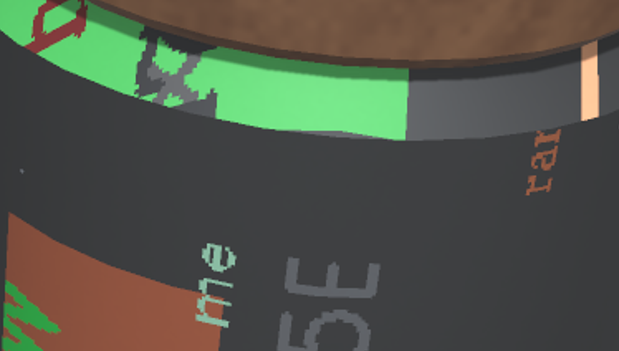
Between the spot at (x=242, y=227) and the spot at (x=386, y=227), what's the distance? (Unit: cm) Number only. 1.4
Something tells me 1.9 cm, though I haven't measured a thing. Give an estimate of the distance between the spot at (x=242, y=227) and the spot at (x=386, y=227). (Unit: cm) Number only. 1.4
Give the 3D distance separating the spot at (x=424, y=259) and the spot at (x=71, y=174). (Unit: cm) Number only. 3.7
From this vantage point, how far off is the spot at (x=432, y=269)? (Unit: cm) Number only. 22.5
